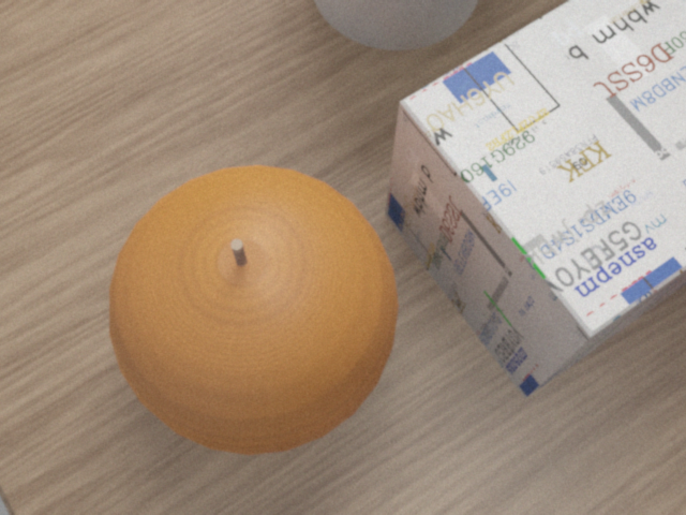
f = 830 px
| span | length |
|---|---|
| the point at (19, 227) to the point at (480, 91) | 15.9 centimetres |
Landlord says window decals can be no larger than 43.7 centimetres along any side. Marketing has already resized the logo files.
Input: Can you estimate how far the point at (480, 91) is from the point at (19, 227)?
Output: 15.9 centimetres
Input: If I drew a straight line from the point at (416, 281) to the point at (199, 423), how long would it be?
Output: 9.5 centimetres
